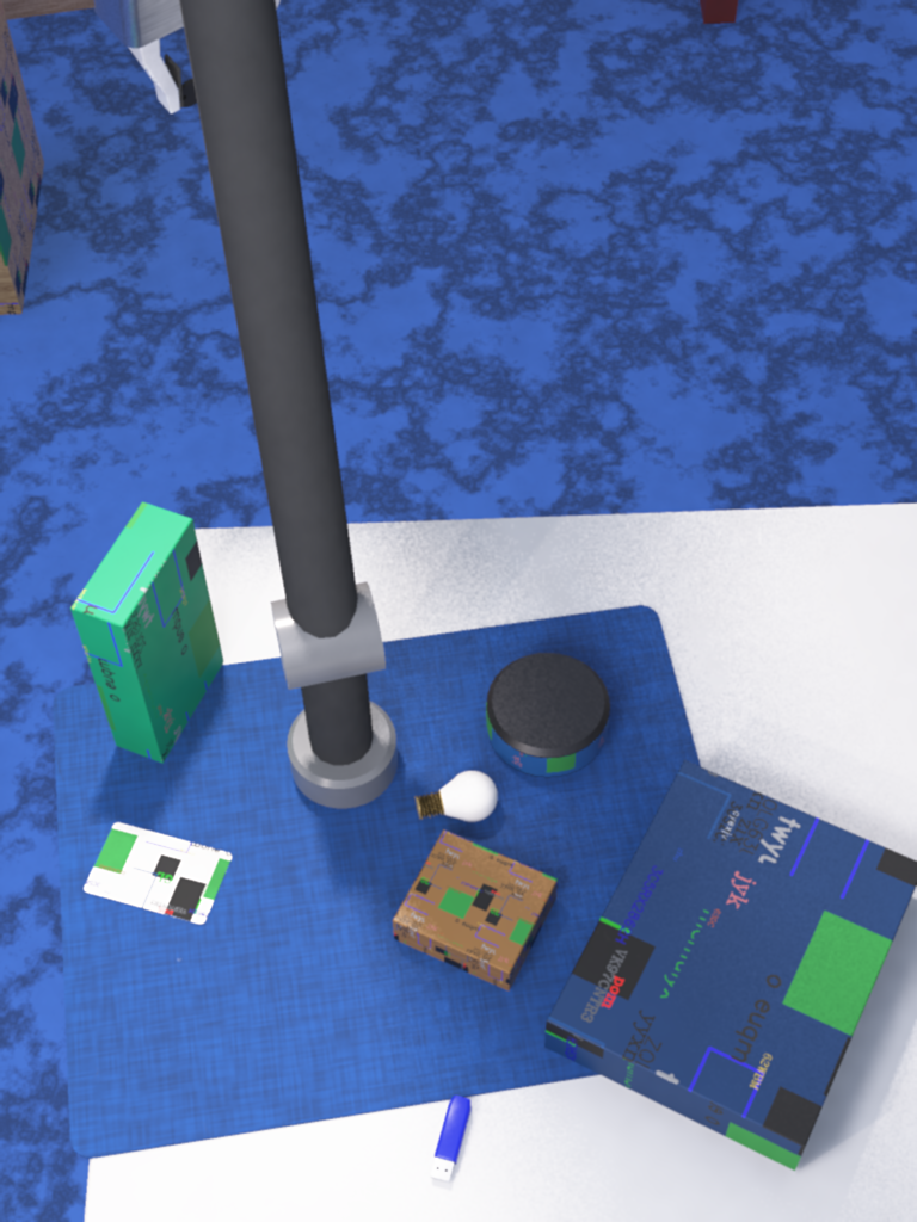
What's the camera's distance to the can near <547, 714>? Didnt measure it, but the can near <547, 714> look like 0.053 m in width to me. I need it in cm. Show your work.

True span ~ 8.3 cm
Endpoints: (486, 714), (608, 714)
Apparent span = 608 - 486 = 122 px
Focal length ~ 1800 px
Depth = focal length * true span / apparent span = 1800 * 8.3 / 122 = 122.5 cm
